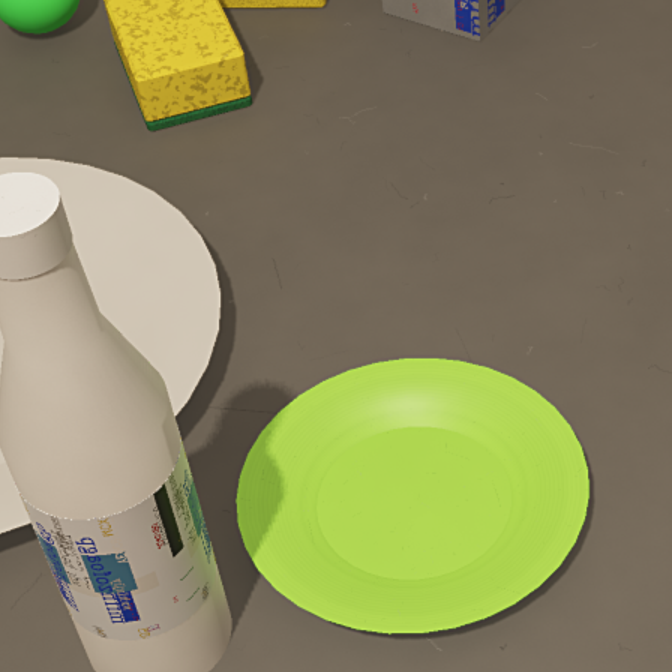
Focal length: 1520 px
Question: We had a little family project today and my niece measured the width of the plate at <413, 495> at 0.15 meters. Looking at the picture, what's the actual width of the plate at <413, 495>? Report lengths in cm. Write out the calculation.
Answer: Physical size = 15.0 cm (given)
There's nothing to calculate: the width is 15.0 cm.
